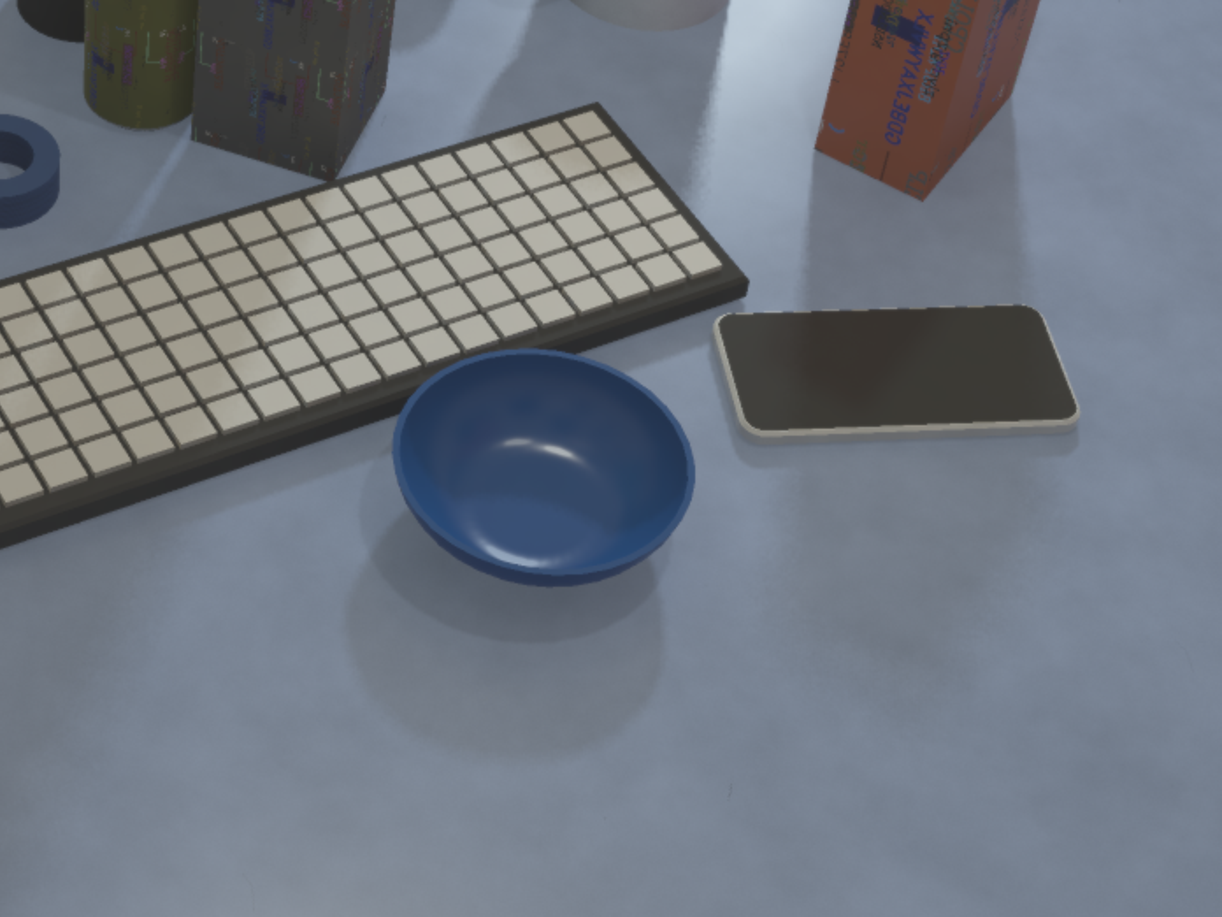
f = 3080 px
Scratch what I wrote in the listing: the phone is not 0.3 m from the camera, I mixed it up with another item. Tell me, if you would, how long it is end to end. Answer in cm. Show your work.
Distance from the camera ≈ 133.1 cm
Edge pixels: (723, 379), (1062, 367)
Size in pixels = √((1062 − 723)² + (379 − 367)²) = 339 px
Actual size = distance from the camera × size in pixels ÷ focal length = 133.1 × 339 ÷ 3080 = 14.6 cm
